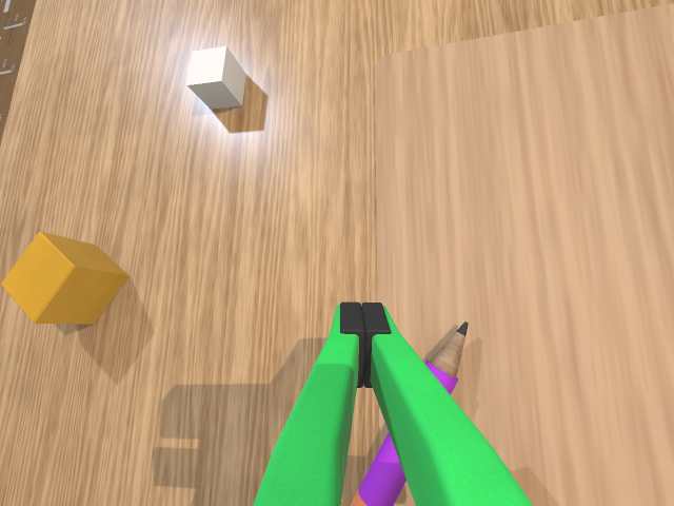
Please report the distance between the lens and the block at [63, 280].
22 cm
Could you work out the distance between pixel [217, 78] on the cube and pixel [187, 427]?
24.1 cm
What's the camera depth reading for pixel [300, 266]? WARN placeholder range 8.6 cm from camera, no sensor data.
23 cm
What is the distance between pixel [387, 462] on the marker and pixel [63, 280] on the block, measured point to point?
22.6 cm
